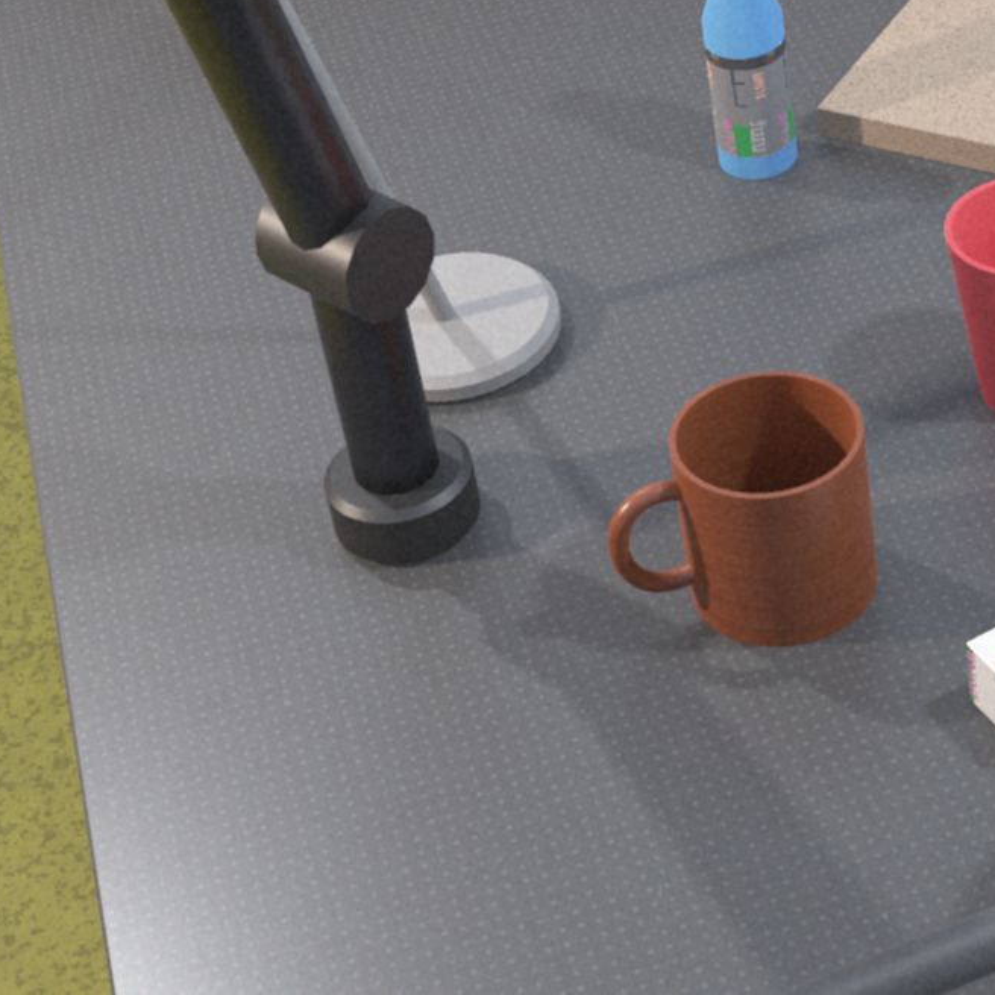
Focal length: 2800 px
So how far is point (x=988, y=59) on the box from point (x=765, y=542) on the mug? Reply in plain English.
Between point (x=988, y=59) on the box and point (x=765, y=542) on the mug, the distance is 0.47 m.

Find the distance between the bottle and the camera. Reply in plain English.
The camera sees the bottle at a depth of 1.55 m.

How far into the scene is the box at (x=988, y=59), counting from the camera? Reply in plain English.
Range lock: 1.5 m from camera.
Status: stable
The distance from the camera to the box at (x=988, y=59) is 1.5 m.

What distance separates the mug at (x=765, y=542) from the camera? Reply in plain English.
Measured from the camera, the mug at (x=765, y=542) is 1.17 m away.

